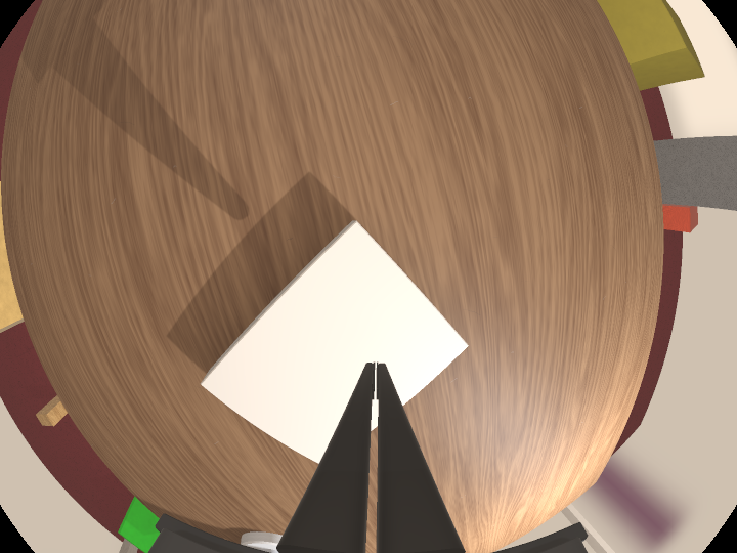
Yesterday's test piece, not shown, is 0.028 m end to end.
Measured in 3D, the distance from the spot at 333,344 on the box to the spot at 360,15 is 0.264 m.
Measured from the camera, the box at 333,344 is 0.175 m away.
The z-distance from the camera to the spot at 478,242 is 0.206 m.
